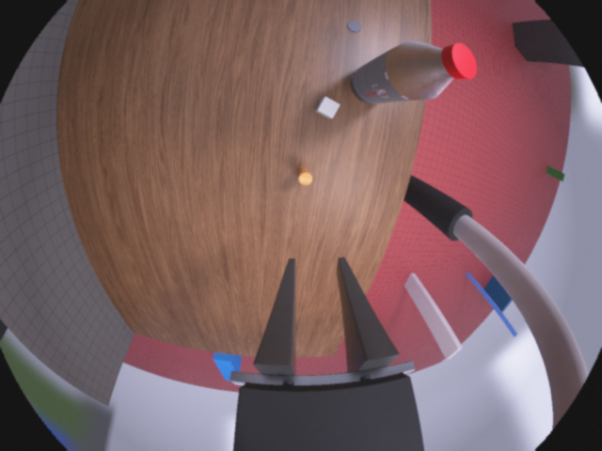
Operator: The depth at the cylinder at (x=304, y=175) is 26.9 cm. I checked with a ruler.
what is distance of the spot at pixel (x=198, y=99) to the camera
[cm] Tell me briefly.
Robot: It's 23.7 cm away.
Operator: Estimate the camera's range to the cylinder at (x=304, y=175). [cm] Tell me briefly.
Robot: Based on your figure, 26.9 cm.
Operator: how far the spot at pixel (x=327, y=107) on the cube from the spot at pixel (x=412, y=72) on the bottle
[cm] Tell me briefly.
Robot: Straight line: 14.1 cm.
